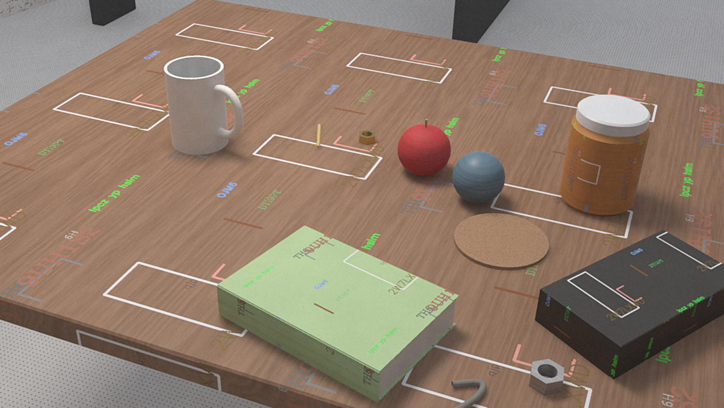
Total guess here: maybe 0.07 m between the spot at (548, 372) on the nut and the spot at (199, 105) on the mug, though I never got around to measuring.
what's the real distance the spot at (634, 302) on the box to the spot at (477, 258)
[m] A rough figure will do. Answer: ~0.16 m
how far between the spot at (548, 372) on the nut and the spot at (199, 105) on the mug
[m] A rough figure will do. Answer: ~0.5 m
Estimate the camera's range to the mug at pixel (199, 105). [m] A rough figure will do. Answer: ~0.96 m
